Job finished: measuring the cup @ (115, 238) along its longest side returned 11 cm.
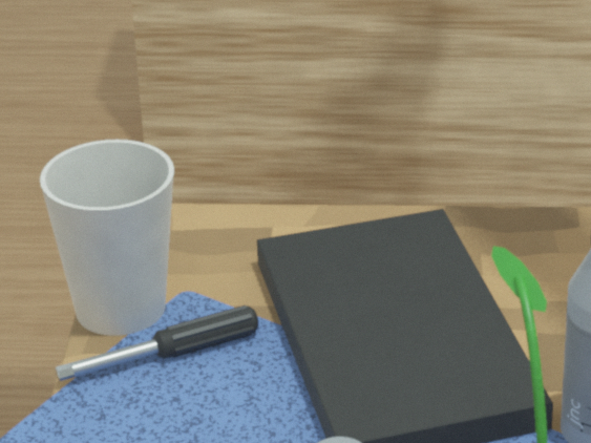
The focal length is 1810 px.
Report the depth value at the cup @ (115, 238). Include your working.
True span ≈ 11.0 cm (given)
Opposite edges: (98, 142), (147, 327)
Span in pixels = √((147 - 98)² + (327 - 142)²) = 191 px
Depth = focal length × true span / span in pixels = 1810 × 11.0 / 191 = 104.2 cm
